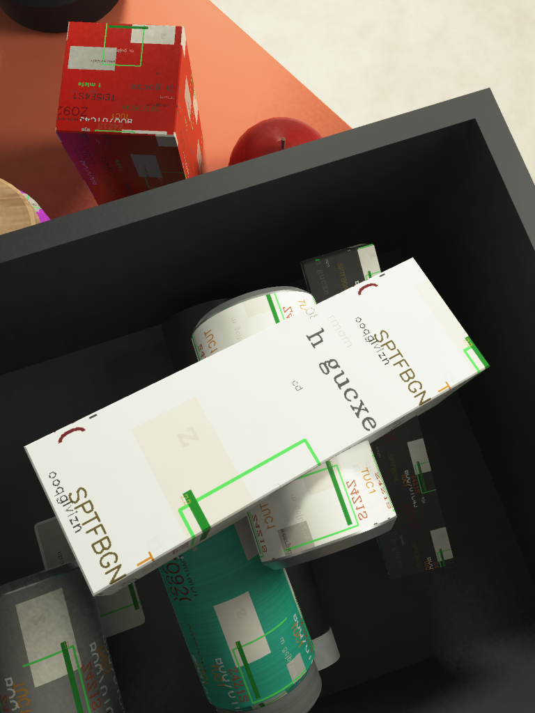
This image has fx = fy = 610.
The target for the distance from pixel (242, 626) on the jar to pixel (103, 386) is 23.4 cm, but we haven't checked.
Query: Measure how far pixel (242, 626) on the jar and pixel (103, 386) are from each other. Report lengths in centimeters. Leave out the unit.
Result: 20.3
